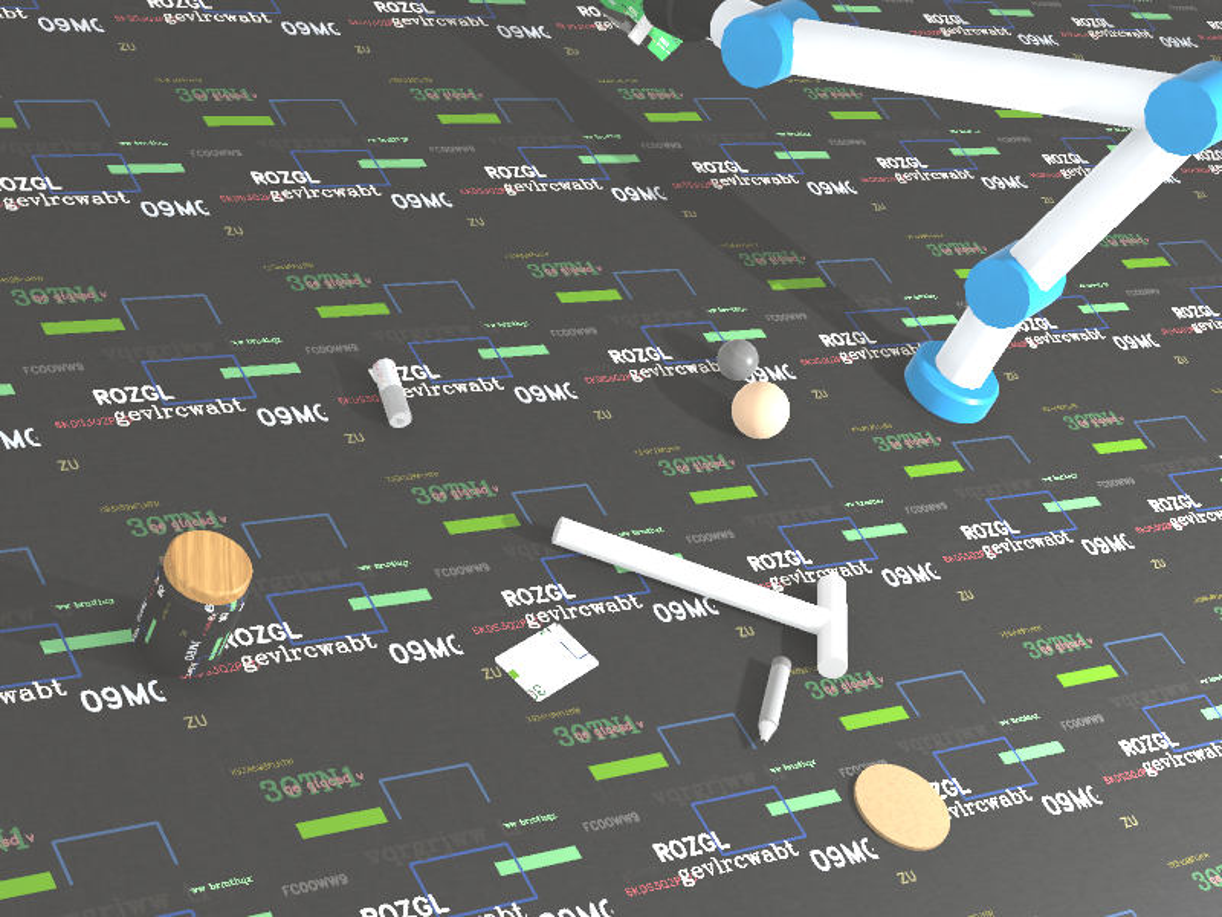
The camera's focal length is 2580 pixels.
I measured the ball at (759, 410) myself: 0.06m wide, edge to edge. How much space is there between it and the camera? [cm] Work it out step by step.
Physical size ~ 6.0 cm (your figure)
Edges: (732, 409), (788, 409)
Size in the image = 788 - 732 = 56 px
Distance = focal length * physical size / size in the image = 2580 * 6.0 / 56 = 276.4 cm
